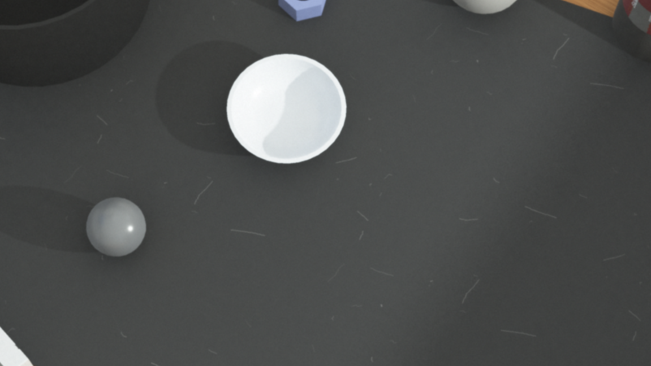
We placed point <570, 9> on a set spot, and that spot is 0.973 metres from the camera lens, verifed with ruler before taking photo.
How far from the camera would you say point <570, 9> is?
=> 0.973 metres
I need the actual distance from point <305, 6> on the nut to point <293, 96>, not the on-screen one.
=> 0.057 metres
